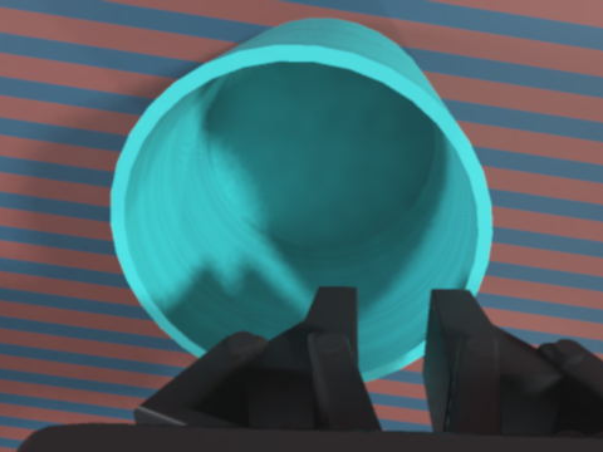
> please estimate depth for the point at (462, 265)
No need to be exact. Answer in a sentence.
The distance from the camera to the point at (462, 265) is 13 cm.
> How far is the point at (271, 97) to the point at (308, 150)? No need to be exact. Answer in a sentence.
The point at (271, 97) and the point at (308, 150) are 2 cm apart.
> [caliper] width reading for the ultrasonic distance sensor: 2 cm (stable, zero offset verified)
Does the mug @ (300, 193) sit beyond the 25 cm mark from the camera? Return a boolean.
False
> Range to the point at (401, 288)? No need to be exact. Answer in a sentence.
In camera coordinates, the point at (401, 288) has a depth of 16 cm.
